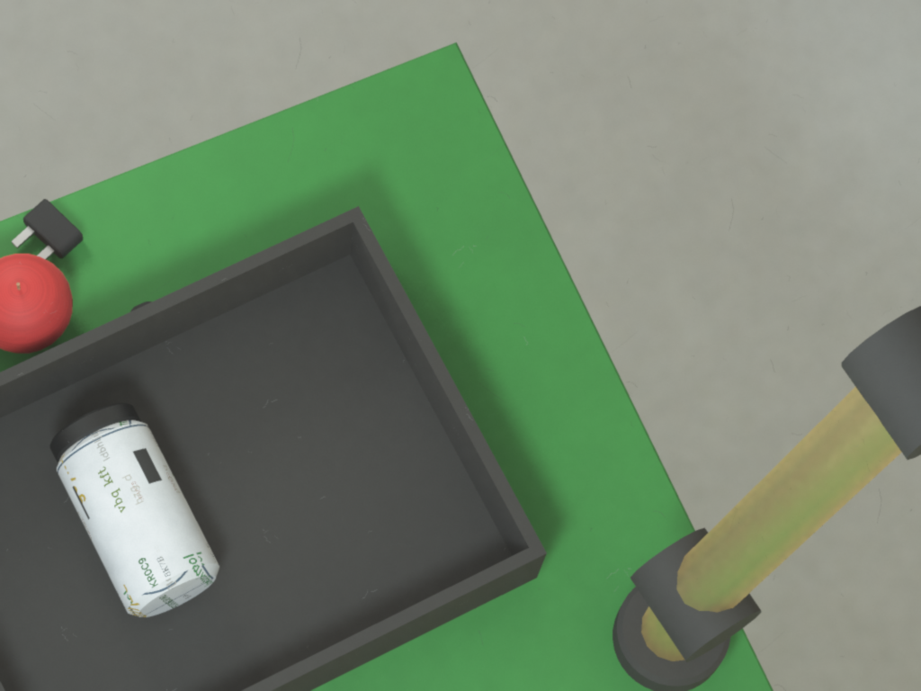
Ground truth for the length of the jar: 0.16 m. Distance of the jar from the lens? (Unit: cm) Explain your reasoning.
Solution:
Real size = 16.0 cm (given)
Opposite edges: (86, 414), (181, 604)
Size in the image = √((181 − 86)² + (604 − 414)²) = 212 px
Focal length ≈ 2940 px
Distance = focal length × real size / size in the image = 2940 × 16.0 / 212 = 221.9 cm
